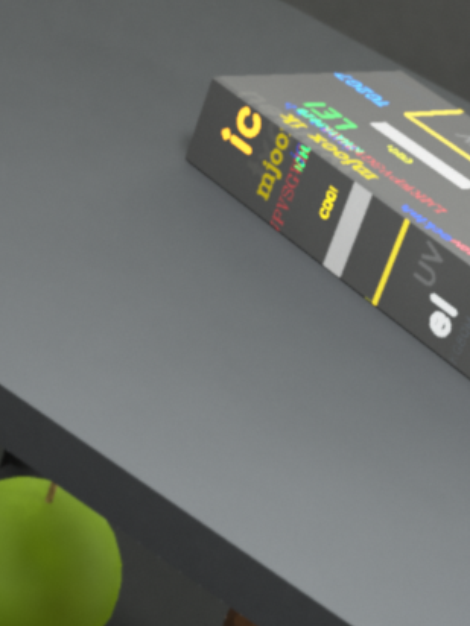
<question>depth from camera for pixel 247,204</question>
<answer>48.9cm</answer>
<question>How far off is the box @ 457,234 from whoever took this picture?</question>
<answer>45.2cm</answer>
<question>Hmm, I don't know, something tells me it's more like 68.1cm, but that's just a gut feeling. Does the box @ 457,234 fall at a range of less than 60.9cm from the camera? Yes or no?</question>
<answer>yes</answer>
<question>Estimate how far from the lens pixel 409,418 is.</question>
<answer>42.1cm</answer>
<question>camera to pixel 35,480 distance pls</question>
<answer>64.2cm</answer>
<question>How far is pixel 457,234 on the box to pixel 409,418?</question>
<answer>5.3cm</answer>
